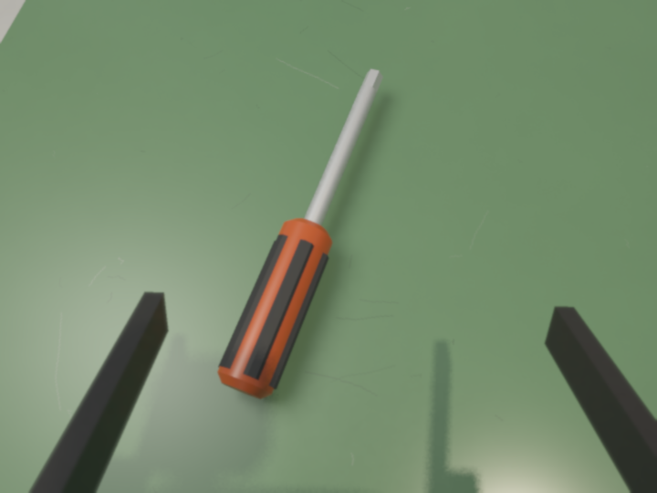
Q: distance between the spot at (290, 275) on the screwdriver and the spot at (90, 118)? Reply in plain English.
Around 0.146 meters.
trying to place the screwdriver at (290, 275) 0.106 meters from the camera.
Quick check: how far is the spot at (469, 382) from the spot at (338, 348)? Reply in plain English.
0.051 meters
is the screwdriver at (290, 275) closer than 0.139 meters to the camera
No
